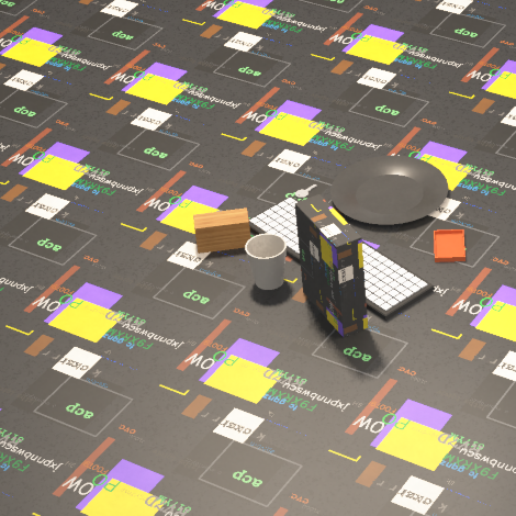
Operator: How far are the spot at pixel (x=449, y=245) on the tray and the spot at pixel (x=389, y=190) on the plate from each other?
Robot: 0.8 feet
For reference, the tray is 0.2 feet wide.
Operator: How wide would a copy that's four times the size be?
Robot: 0.8 feet
